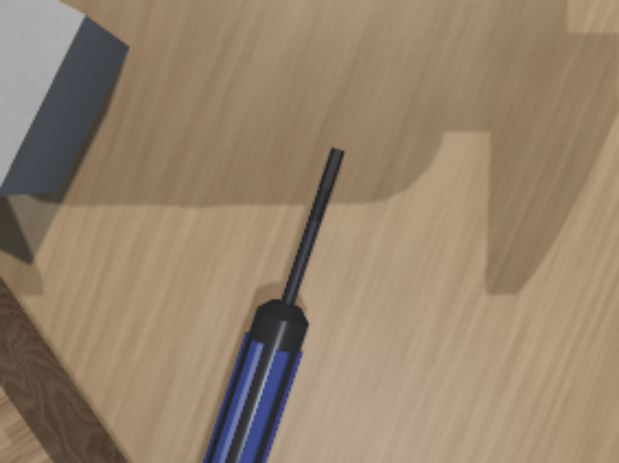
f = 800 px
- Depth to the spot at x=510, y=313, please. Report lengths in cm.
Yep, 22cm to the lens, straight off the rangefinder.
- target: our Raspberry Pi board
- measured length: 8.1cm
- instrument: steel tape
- 22cm
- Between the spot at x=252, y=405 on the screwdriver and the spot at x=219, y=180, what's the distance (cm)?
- Approx. 6cm
